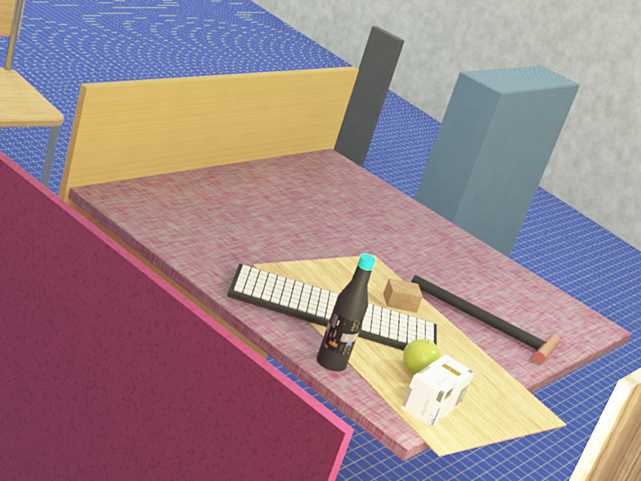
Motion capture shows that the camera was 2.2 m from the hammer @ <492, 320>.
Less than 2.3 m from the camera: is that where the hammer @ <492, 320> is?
yes
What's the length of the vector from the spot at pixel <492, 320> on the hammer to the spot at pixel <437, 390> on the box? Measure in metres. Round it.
Straight line: 0.4 m.
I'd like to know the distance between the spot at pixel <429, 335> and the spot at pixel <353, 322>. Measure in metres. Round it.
0.3 m
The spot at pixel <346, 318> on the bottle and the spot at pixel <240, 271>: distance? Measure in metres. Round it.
Straight line: 0.3 m.
